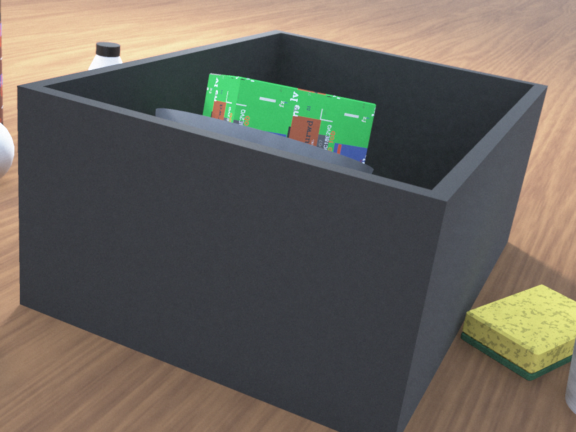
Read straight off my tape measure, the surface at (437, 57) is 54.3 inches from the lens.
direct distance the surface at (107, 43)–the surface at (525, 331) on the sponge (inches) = 18.9
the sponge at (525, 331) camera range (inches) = 17.6
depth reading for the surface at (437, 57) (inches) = 54.3
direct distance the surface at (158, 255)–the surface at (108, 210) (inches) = 1.4
